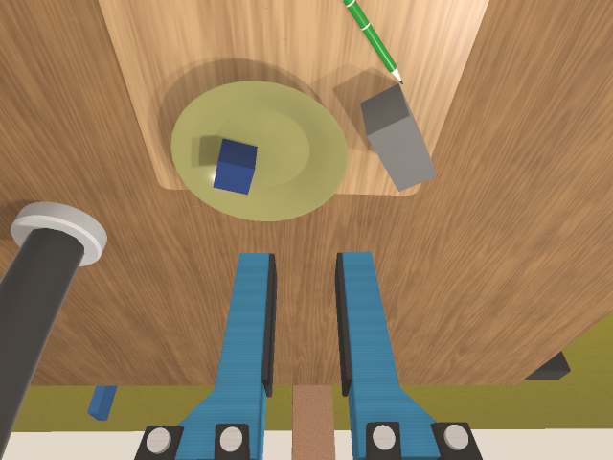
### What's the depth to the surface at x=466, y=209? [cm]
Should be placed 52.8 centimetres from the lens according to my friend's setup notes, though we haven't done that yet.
It's roughly 41.9 centimetres from the lens.

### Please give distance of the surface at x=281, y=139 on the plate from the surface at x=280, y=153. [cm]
Roughly 1.6 centimetres in a straight line.

